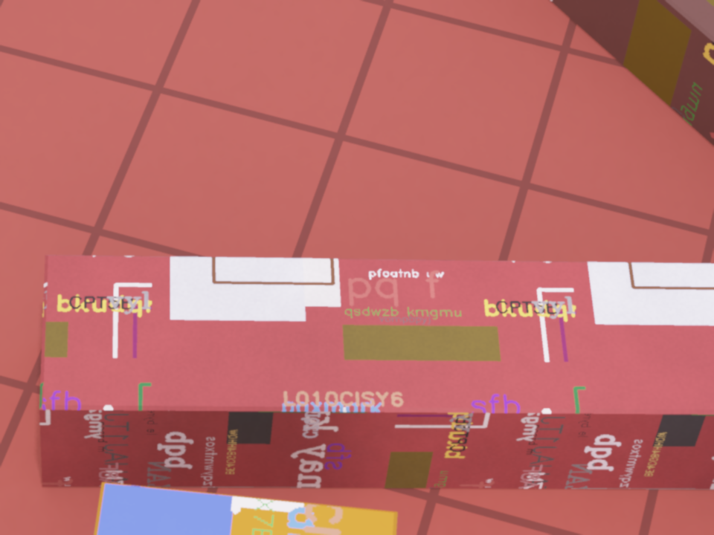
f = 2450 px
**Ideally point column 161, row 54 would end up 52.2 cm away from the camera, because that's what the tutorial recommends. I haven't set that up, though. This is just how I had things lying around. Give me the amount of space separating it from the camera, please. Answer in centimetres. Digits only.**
68.7

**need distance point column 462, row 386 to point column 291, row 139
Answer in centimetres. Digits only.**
11.7

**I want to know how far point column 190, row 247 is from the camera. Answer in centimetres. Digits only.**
64.8

